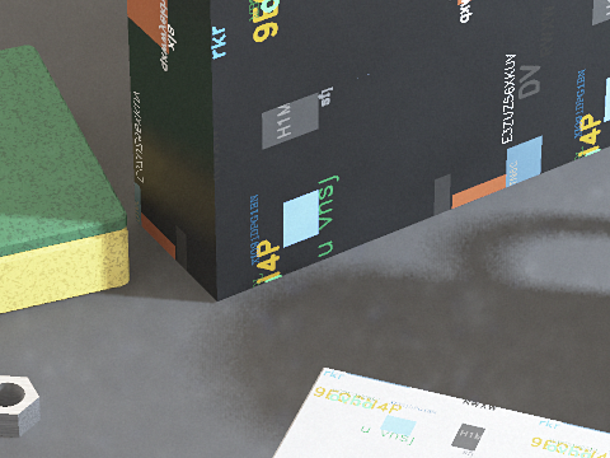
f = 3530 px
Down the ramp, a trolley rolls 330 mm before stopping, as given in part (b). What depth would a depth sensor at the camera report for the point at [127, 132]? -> Roughly 1310 mm from the viewpoint.
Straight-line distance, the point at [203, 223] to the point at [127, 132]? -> Straight line: 105 mm.
